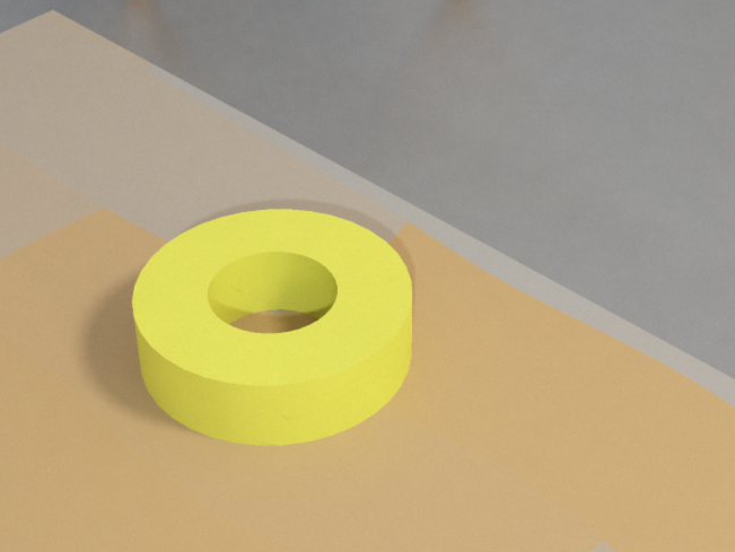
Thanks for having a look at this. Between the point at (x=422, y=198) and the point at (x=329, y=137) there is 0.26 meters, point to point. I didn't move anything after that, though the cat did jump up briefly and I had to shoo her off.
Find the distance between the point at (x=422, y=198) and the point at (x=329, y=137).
0.26 meters.
